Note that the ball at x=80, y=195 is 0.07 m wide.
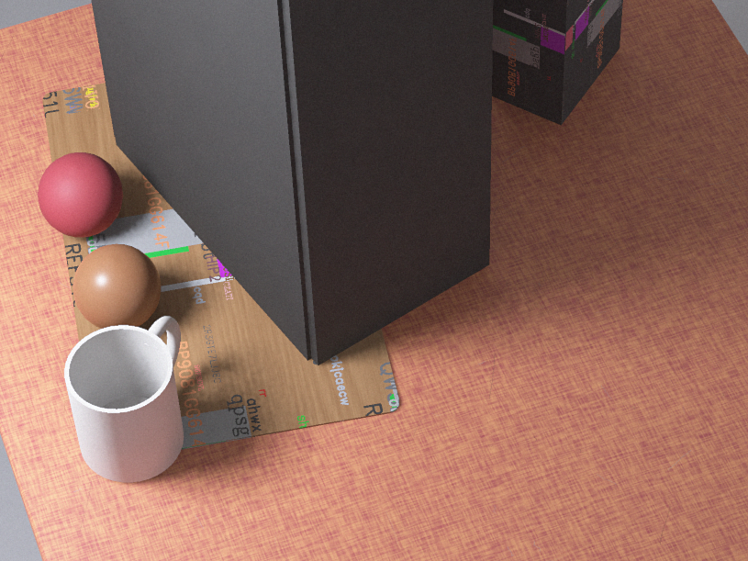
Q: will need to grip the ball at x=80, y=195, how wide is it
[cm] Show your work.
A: True size = 7.0 cm (your figure)
There's nothing to calculate: the width is 7.0 cm.
